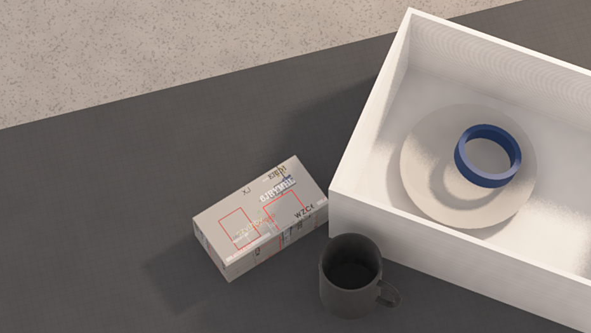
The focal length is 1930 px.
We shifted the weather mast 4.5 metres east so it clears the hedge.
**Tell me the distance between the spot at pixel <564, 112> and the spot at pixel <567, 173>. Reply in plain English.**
The direct distance between the spot at pixel <564, 112> and the spot at pixel <567, 173> works out to 0.1 metres.

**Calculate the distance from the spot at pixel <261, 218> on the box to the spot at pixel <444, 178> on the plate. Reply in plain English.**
Straight-line distance, the spot at pixel <261, 218> on the box to the spot at pixel <444, 178> on the plate: 0.3 metres.

